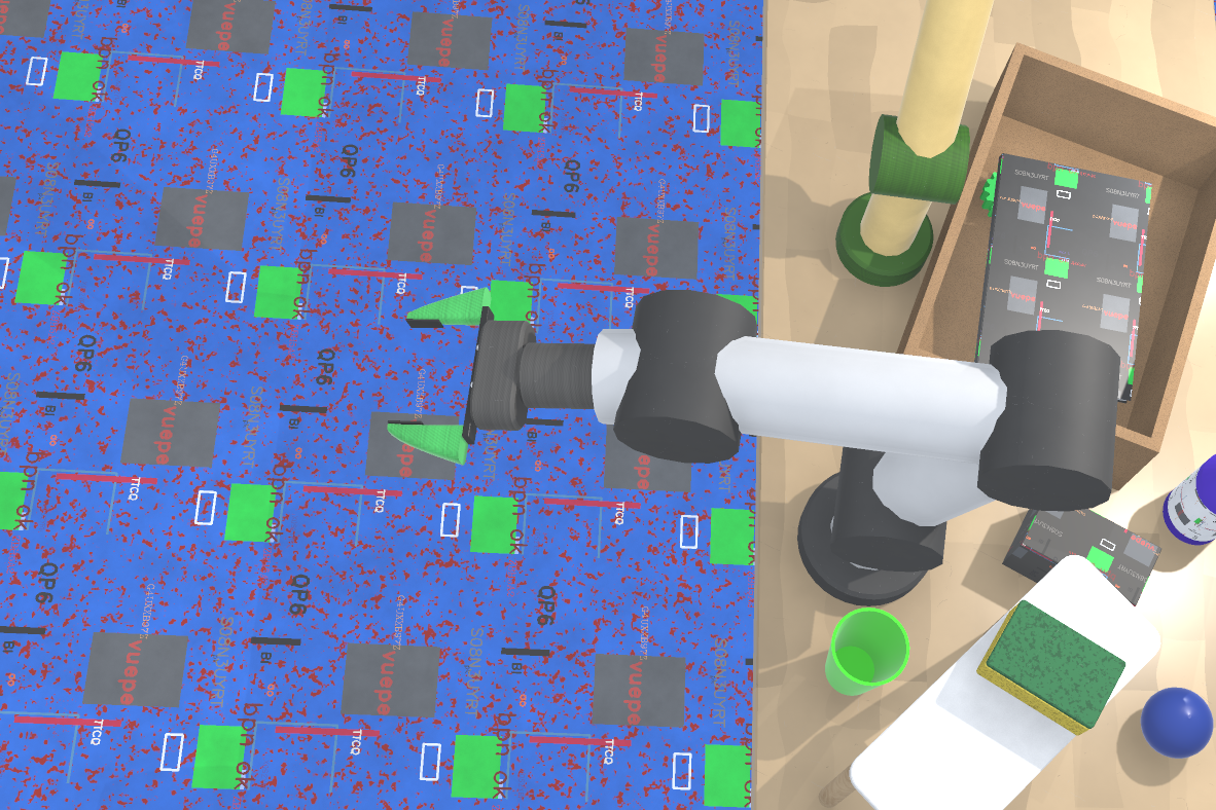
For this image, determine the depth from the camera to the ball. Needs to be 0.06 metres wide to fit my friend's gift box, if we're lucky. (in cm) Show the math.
Physical span ≈ 6.4 cm
Opposite edges: (1141, 722), (1212, 722)
Apparent span = 1212 - 1141 = 71 px
Focal length ≈ 1670 px
Depth = focal length × physical span / apparent span = 1670 × 6.4 / 71 = 150.5 cm
